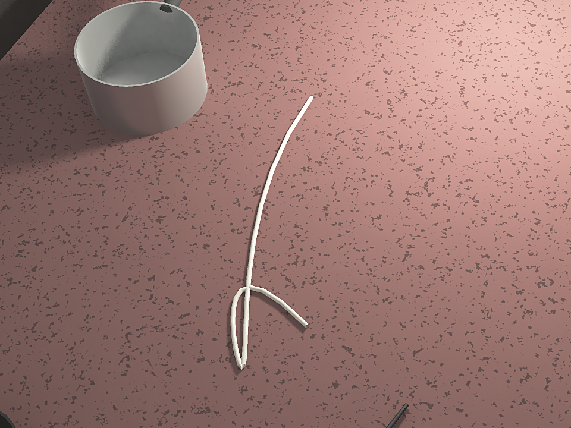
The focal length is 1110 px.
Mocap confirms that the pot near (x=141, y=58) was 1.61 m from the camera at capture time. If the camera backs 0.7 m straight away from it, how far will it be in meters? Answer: 2.31 m.
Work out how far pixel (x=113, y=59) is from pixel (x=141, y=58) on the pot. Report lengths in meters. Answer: Around 0.04 m.
